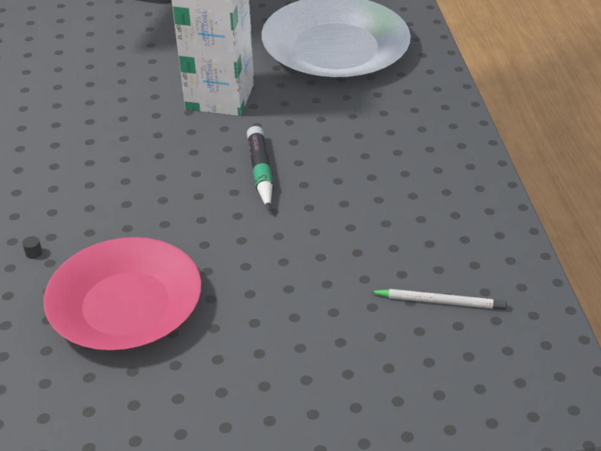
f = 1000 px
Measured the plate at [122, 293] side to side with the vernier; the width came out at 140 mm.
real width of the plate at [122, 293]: 140 mm.
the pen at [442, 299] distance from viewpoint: 939 mm.
